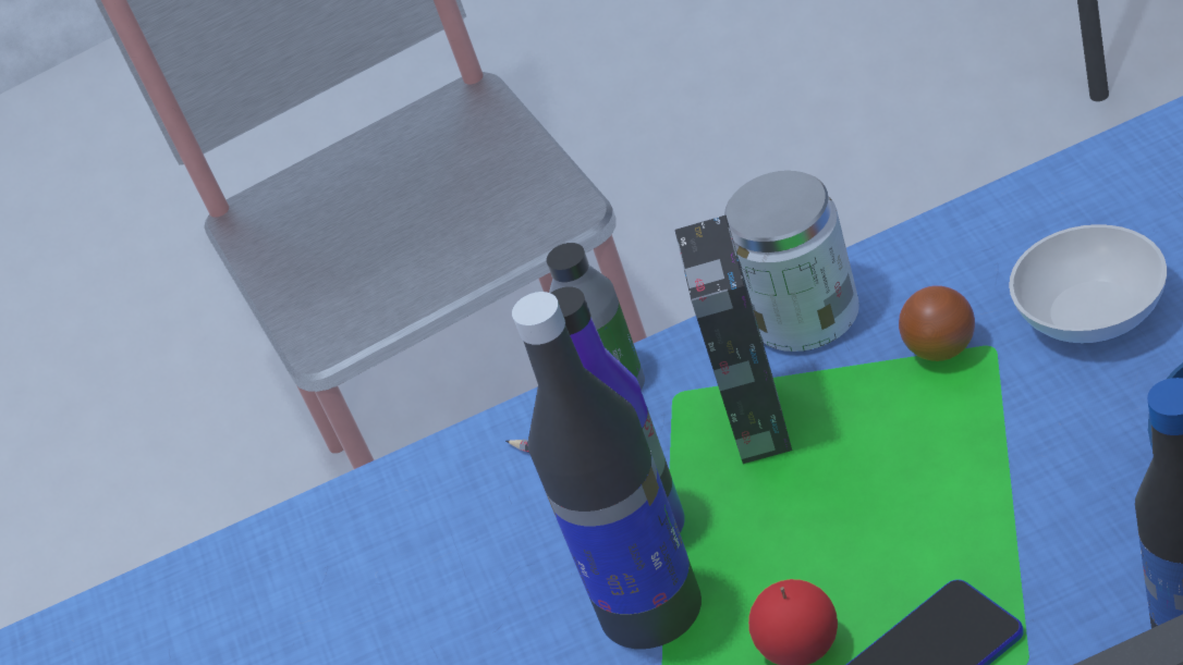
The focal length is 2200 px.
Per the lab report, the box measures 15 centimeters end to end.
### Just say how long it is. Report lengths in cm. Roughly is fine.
15 centimeters end to end.

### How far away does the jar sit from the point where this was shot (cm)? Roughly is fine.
The depth is 131 centimeters.

